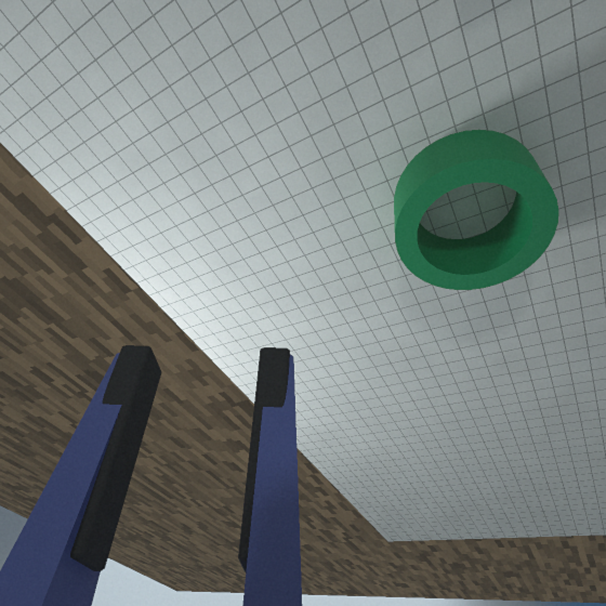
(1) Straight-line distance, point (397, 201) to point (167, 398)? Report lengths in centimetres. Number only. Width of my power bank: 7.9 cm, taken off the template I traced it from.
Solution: 205.5
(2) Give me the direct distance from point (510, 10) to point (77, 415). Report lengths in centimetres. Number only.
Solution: 269.1
